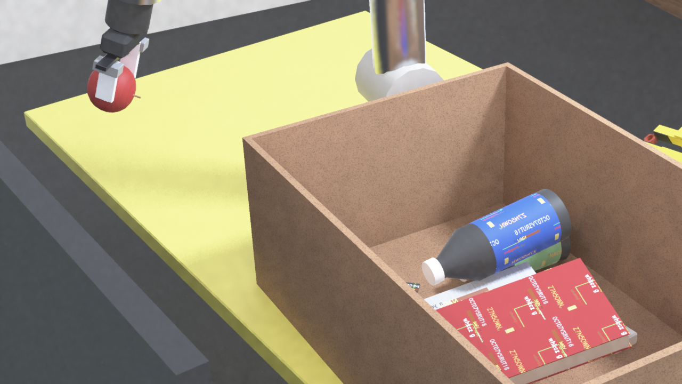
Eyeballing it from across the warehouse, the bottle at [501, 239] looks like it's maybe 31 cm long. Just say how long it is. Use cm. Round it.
Approximately 19 cm.
